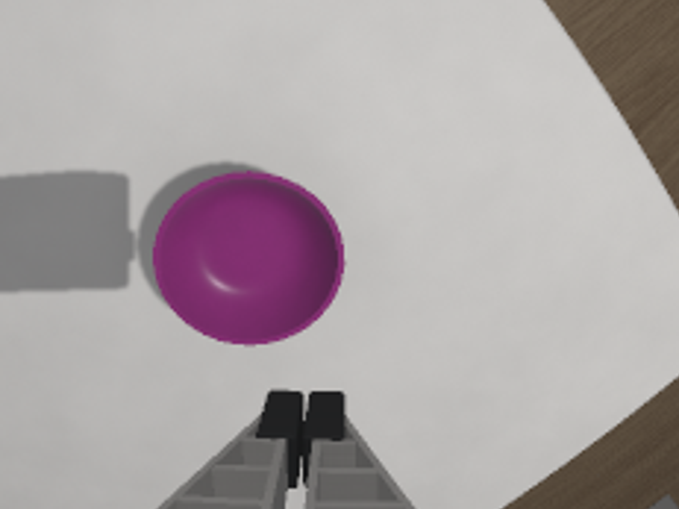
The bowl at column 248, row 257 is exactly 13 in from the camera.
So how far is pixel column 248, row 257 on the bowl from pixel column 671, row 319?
approx. 11 in
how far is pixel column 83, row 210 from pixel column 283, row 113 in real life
approx. 4.5 in
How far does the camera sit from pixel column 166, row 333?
approx. 13.8 in
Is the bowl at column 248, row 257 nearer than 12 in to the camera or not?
no
